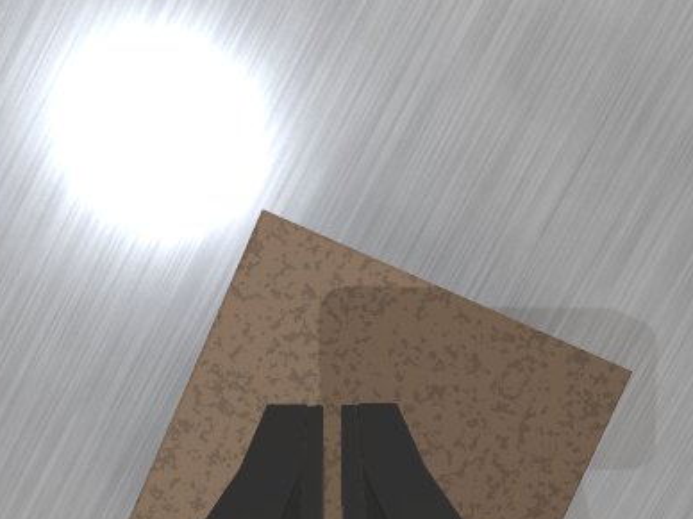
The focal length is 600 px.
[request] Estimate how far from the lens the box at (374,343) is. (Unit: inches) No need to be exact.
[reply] 5 inches
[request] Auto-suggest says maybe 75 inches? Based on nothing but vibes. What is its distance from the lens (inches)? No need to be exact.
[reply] 5 inches
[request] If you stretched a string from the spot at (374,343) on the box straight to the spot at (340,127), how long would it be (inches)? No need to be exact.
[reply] 3 inches
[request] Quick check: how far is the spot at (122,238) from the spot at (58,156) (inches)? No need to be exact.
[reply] 1 inch
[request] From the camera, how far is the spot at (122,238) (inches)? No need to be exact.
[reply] 6 inches
